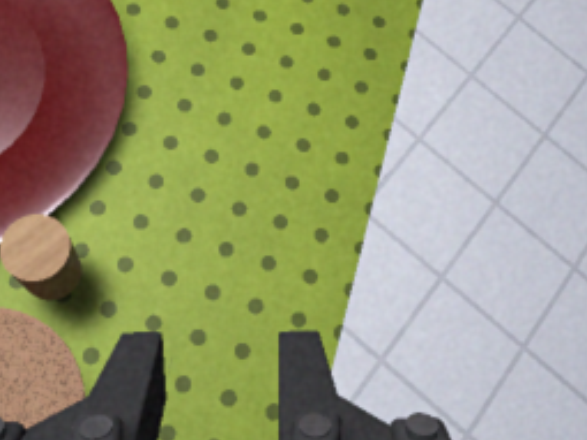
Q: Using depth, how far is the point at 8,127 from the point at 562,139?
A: ~12.6 in.
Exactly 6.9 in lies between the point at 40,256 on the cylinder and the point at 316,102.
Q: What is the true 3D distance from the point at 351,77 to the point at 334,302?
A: ~5.1 in.
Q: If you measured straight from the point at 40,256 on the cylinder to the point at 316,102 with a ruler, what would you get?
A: 6.9 in.
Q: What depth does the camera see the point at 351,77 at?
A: ~16.2 in.
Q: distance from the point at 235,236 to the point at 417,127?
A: ~4.8 in.
